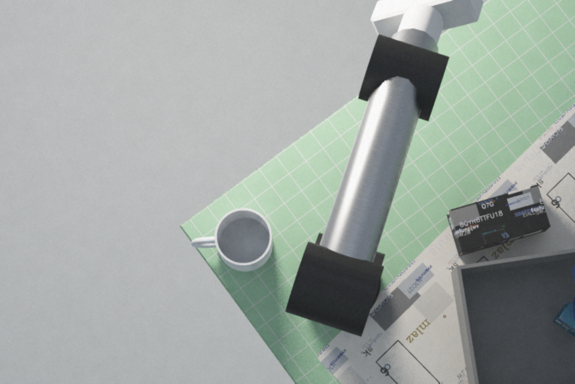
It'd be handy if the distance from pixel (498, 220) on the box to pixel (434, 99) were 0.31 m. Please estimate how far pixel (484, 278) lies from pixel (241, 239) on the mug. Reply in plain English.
Roughly 0.37 m.
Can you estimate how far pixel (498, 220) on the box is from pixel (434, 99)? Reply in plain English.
roughly 0.4 m
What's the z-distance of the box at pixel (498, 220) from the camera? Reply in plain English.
Its depth is about 3.22 m.
